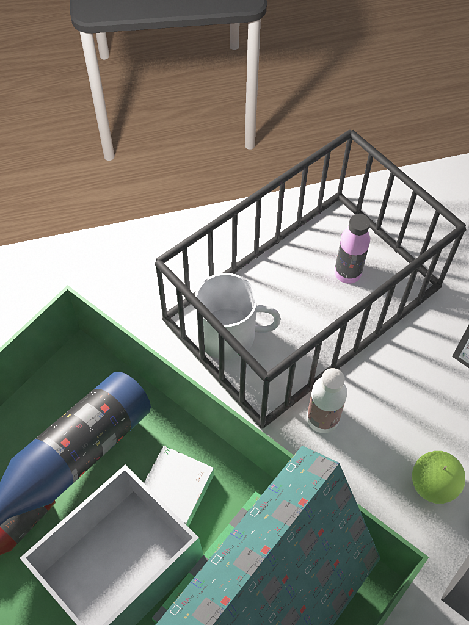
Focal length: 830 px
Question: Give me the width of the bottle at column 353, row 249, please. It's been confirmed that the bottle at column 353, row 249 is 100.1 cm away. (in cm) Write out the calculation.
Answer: Distance ~ 100.1 cm, as given
Edge pixels: (339, 245), (367, 251)
Apparent size = sqrt((367 - 339)**2 + (251 - 245)**2) = 29 px
True size = distance * apparent size / focal length = 100.1 * 29 / 830 = 3.5 cm
